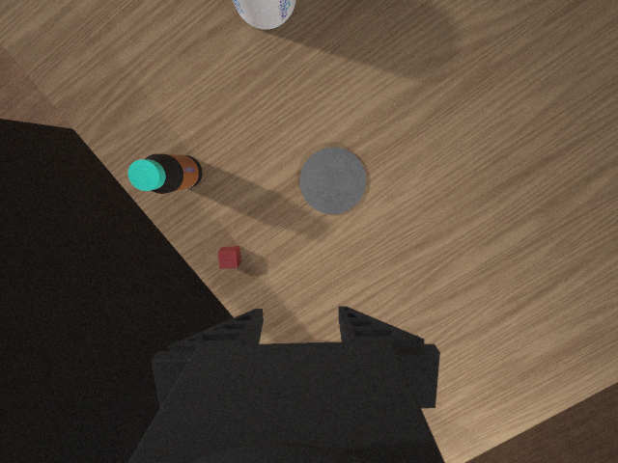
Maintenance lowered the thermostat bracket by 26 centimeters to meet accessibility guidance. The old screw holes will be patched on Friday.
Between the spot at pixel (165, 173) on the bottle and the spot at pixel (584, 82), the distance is 52.1 centimeters.
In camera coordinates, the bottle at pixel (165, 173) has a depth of 29.8 centimeters.
